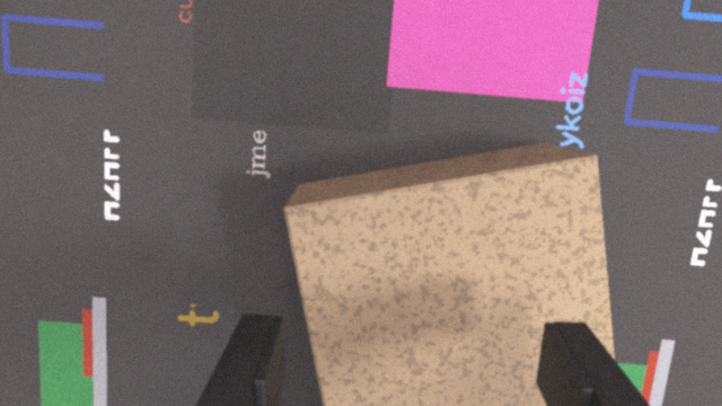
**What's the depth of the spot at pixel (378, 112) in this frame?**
~6.4 in

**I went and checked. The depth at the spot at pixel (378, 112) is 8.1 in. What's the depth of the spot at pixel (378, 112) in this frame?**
8.1 in

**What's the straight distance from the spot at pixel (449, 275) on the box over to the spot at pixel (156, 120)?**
~4.9 in

